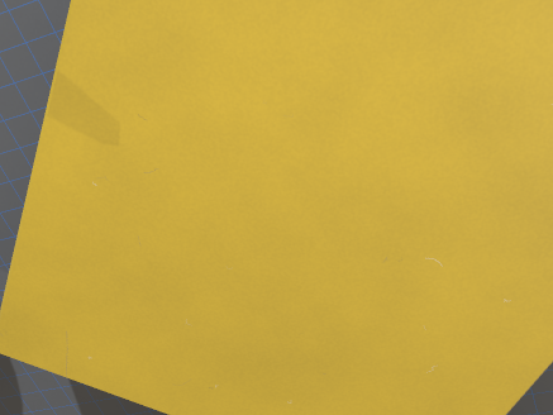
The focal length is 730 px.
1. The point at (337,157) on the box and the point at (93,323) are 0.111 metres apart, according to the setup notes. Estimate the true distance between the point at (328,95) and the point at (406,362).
0.103 metres
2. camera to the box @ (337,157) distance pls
0.212 metres
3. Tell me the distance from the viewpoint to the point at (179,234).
0.233 metres
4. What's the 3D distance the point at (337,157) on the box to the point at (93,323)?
0.111 metres
